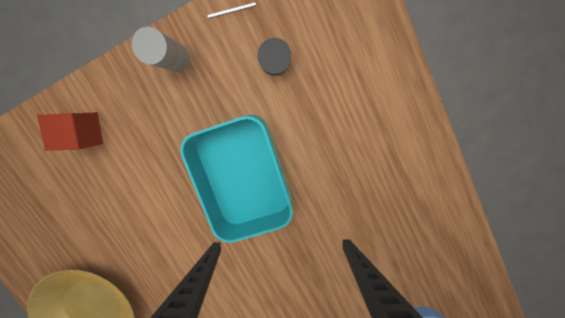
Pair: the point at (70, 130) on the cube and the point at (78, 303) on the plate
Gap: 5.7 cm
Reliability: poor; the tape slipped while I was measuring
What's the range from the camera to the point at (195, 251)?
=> Roughly 35.1 cm.
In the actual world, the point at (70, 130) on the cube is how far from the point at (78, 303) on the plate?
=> approx 27.1 cm
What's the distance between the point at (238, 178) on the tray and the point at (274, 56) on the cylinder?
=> Approximately 15.6 cm.
